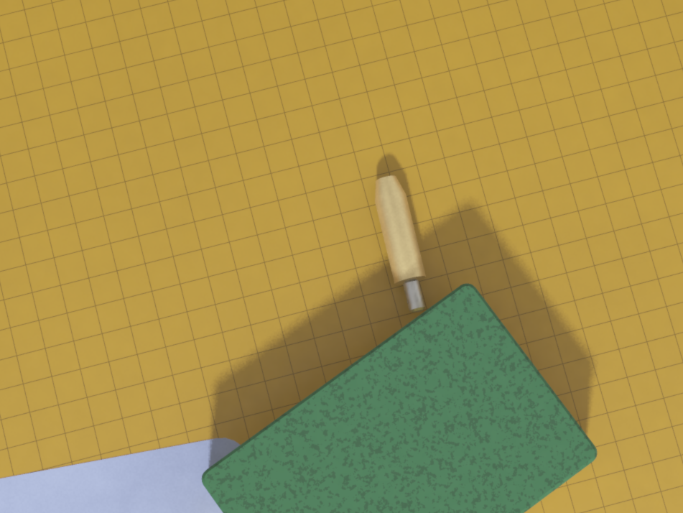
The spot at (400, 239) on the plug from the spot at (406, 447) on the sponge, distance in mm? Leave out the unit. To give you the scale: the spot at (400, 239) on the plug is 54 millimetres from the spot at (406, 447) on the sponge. 54
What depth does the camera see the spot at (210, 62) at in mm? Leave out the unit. 465
